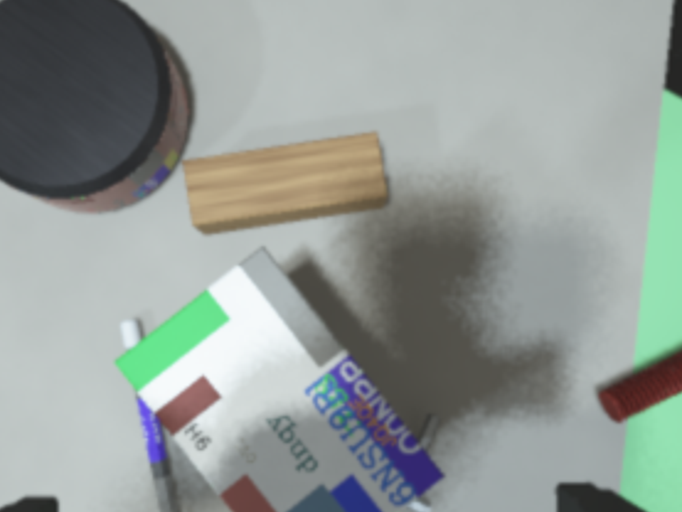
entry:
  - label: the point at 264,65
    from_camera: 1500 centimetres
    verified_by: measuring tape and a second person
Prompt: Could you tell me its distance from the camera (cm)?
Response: I think there's been a mix-up: it looks like 27.9 centimetres, not 1500 centimetres.

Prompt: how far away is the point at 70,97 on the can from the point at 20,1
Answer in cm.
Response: 4.1 centimetres

